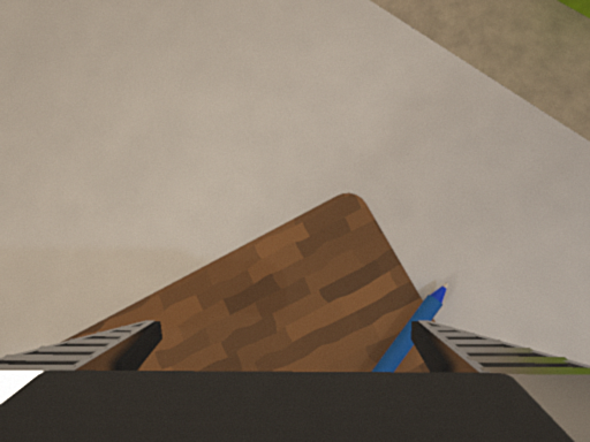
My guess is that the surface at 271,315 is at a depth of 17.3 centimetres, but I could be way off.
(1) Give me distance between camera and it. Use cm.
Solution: 19.3 centimetres
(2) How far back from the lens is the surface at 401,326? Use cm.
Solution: 18.3 centimetres
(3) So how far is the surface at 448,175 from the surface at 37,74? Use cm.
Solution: 33 centimetres
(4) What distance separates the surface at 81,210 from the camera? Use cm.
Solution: 22.2 centimetres
